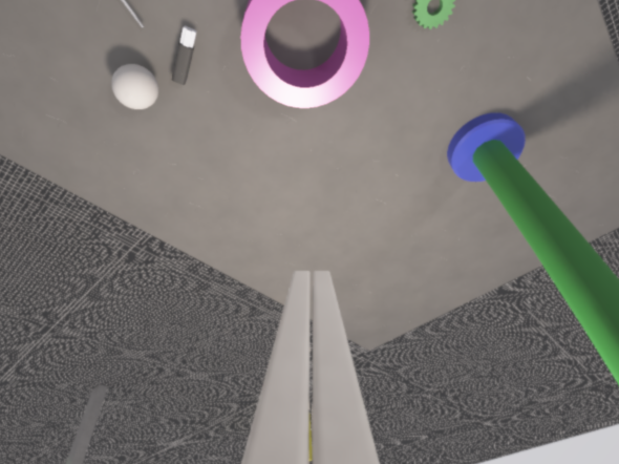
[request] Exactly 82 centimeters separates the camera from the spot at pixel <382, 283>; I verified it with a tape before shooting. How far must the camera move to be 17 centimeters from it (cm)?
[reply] 65 centimeters
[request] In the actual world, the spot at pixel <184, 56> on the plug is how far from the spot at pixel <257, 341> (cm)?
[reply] ~219 centimeters
